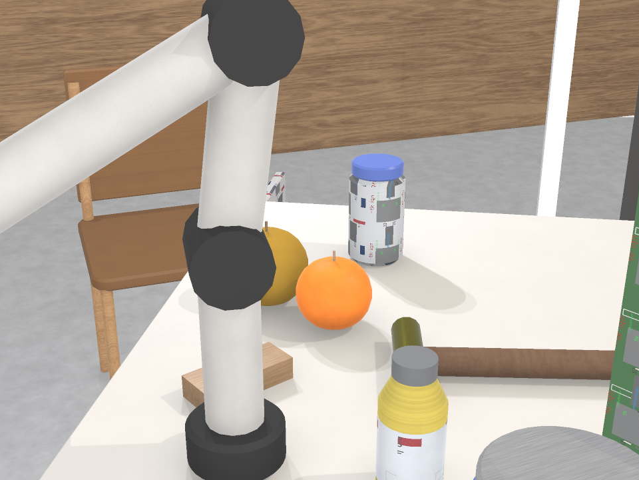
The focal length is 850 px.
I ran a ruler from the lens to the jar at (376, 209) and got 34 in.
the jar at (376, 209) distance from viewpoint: 34 in
